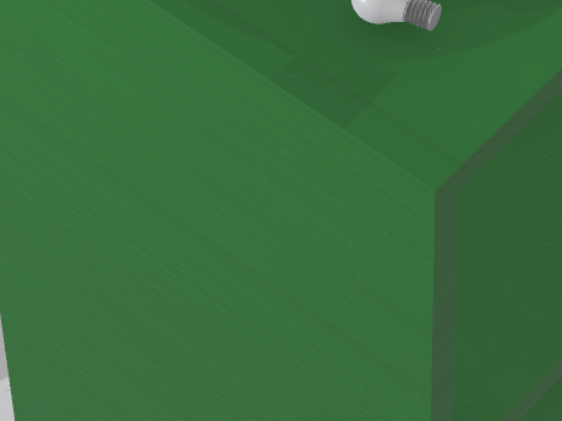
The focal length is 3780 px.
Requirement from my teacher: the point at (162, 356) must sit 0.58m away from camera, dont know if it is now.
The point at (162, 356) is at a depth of 1.77m.
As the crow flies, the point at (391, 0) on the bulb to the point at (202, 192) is 0.15m.
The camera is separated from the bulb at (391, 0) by 1.53m.
